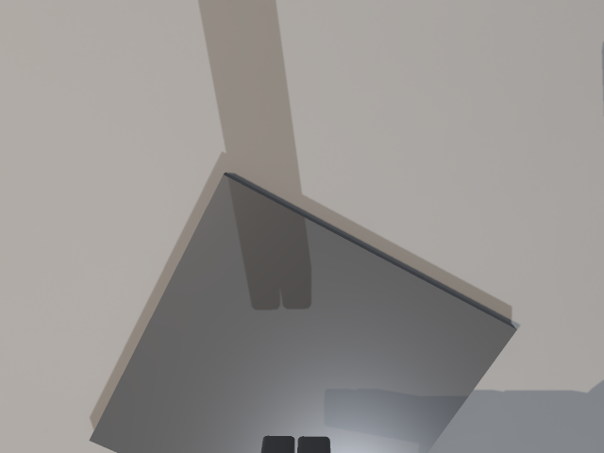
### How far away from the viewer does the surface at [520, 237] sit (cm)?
12.8 cm

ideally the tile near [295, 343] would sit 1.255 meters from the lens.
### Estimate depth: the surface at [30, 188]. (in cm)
12.4 cm

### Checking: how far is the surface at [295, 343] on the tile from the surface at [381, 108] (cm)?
6.6 cm

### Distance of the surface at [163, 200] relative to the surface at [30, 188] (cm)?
3.4 cm

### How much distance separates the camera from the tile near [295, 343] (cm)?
13.2 cm

